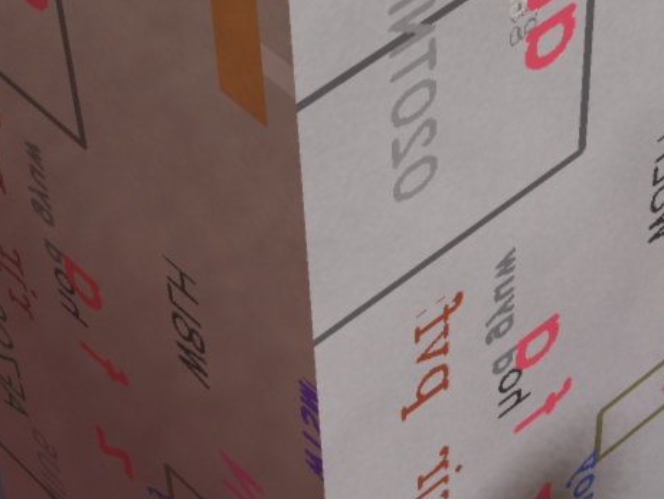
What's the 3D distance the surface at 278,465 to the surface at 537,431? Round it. 4 cm
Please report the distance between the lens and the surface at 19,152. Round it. Looks like 25 cm.
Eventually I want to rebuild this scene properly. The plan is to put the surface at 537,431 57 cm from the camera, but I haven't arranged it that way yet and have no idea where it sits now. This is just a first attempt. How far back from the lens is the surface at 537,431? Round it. Close to 27 cm.
